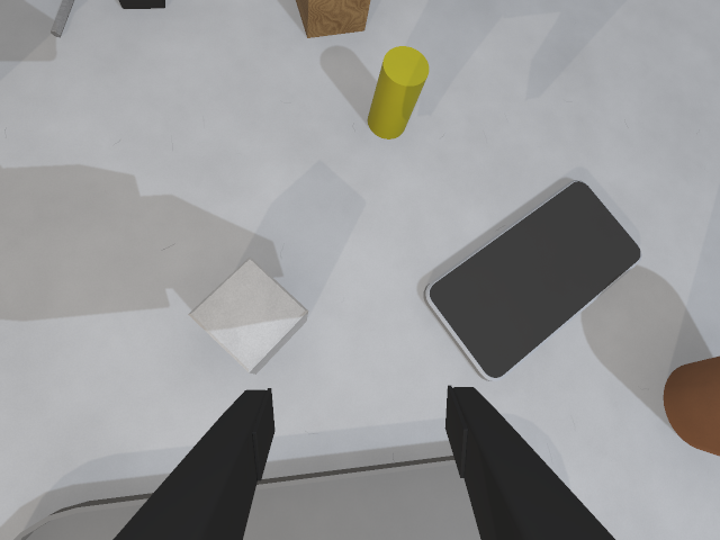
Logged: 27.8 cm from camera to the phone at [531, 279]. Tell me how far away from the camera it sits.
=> 27.8 cm
